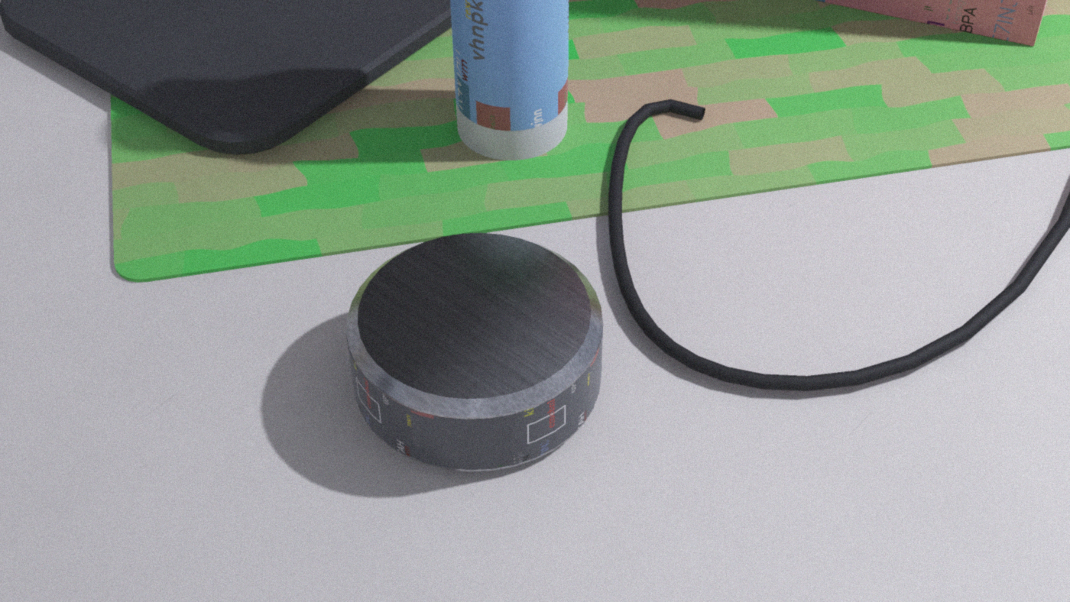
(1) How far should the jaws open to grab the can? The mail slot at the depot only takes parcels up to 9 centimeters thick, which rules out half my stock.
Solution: roughly 8.2 centimeters
